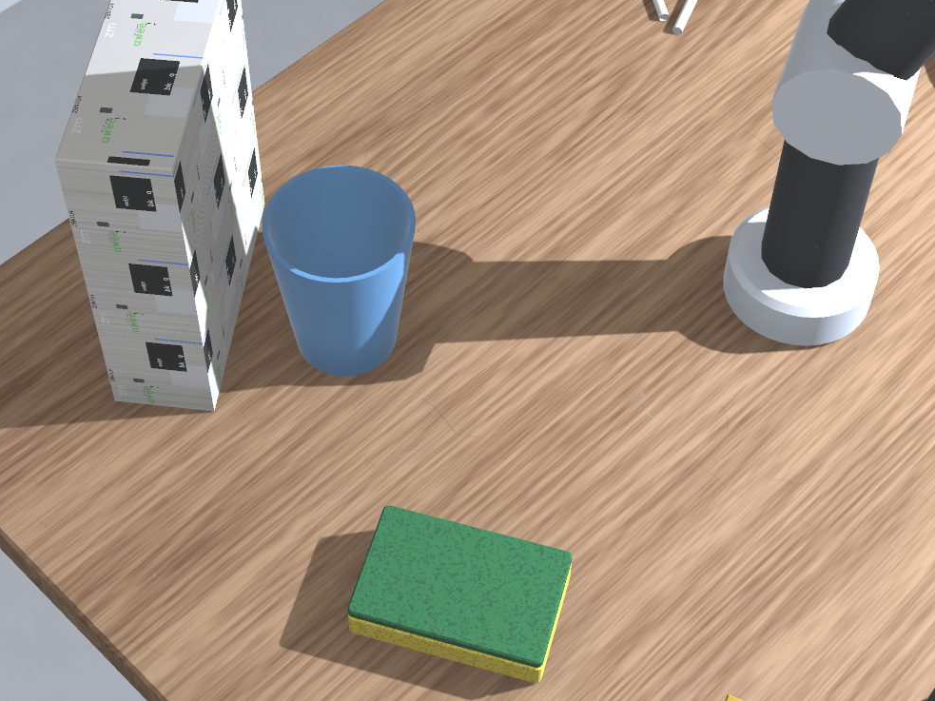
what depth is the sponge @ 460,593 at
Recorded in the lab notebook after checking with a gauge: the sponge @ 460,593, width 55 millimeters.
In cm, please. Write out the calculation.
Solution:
Real size ≈ 5.5 cm (as stated)
Edge pixels: (440, 657), (476, 527)
Size in the image = √((476 − 440)² + (657 − 527)²) = 135 px
Focal length ≈ 1780 px
Distance = focal length × real size / size in the image = 1780 × 5.5 / 135 = 72.5 cm
